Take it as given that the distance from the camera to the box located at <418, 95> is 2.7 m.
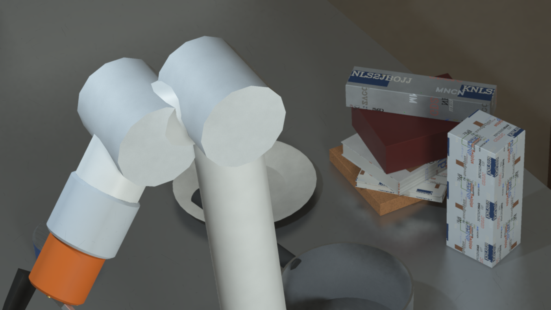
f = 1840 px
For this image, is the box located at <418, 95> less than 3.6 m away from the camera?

yep

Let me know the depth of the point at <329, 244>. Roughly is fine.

2.5 m

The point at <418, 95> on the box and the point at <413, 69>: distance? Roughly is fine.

2.1 m

